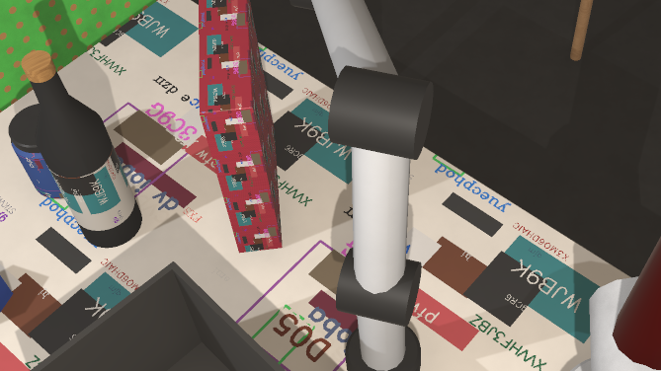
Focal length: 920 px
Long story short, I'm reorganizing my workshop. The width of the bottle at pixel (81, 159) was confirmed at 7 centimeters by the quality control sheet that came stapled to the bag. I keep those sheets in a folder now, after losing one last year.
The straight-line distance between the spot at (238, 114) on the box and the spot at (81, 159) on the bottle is 20 centimeters.
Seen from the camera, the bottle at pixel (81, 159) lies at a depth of 99 centimeters.
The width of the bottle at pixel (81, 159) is 7 centimeters.
